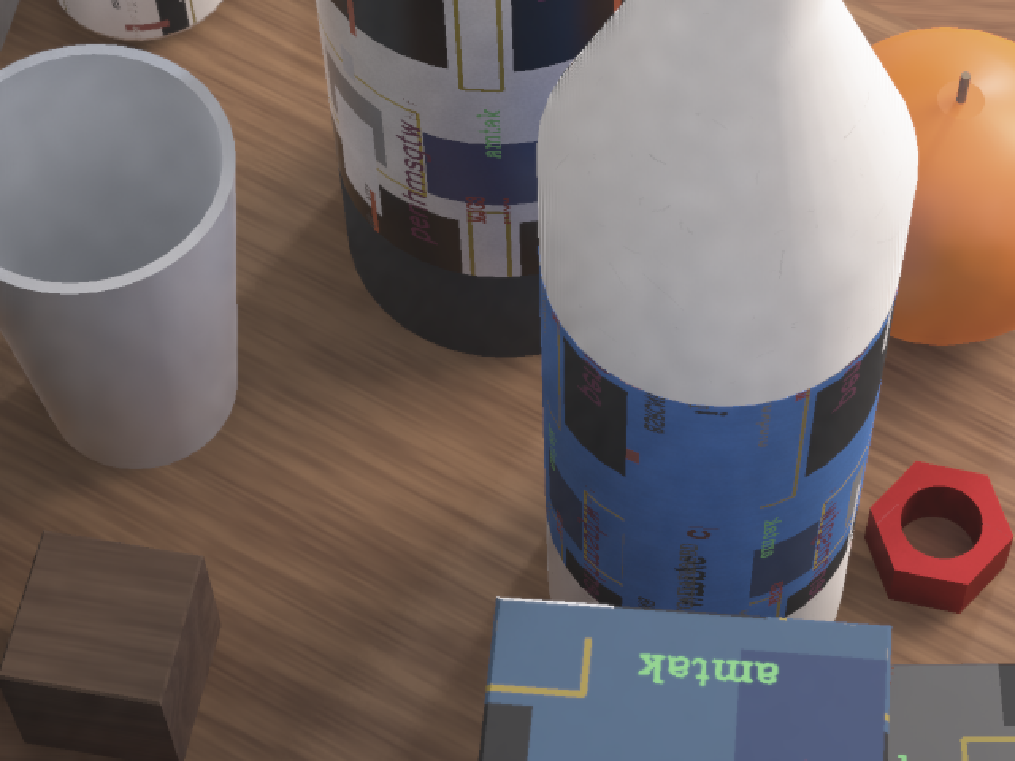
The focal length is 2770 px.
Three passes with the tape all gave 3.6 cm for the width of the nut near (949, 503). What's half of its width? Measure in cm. That would be 1.8 cm.
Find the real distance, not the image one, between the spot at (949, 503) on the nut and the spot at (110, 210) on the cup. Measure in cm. Straight line: 22.6 cm.
